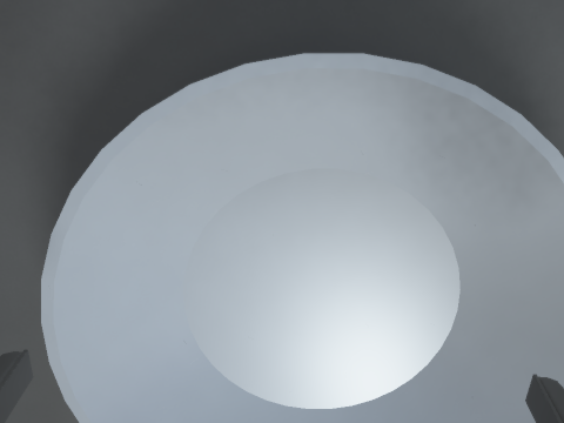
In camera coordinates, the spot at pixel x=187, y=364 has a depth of 6.5 inches.
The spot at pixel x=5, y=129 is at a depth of 5.8 inches.
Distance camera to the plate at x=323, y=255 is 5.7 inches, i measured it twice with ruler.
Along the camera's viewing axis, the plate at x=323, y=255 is 5.7 inches out.
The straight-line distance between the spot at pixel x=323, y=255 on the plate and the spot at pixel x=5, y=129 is 3.3 inches.
